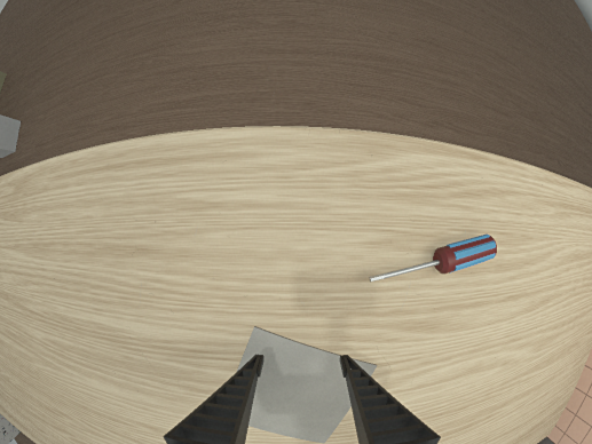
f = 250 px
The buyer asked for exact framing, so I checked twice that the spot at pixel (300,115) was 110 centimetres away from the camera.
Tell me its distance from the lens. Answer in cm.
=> 110 centimetres
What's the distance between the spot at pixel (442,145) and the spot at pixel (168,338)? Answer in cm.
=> 31.9 centimetres
